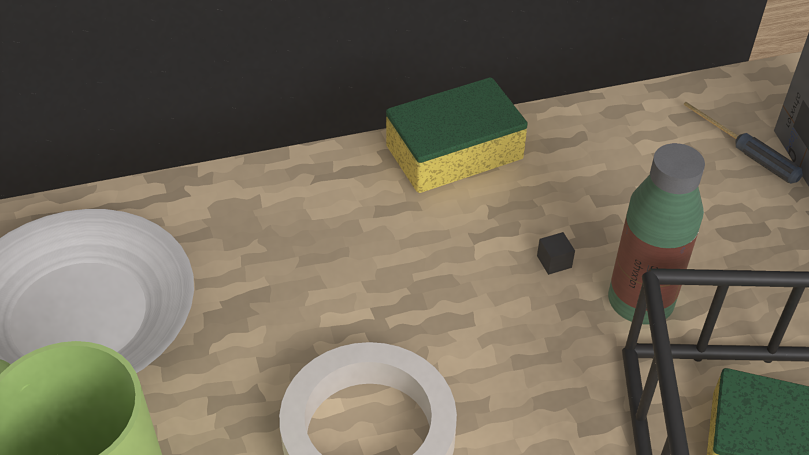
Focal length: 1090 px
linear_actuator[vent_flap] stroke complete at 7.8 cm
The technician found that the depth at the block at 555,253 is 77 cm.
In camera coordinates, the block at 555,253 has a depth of 77 cm.
